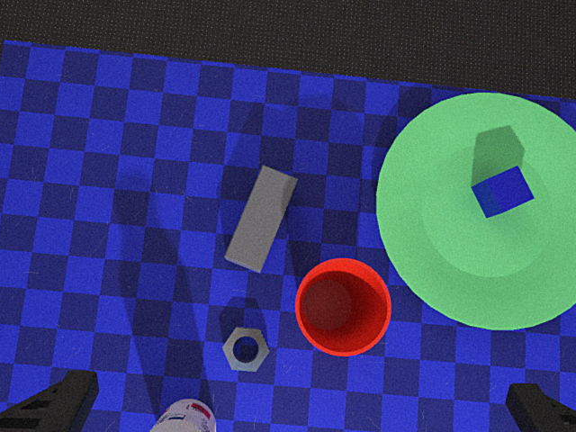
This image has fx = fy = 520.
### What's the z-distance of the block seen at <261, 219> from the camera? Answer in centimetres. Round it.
48 cm

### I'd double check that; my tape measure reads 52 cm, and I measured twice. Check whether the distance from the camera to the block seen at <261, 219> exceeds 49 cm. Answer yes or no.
yes

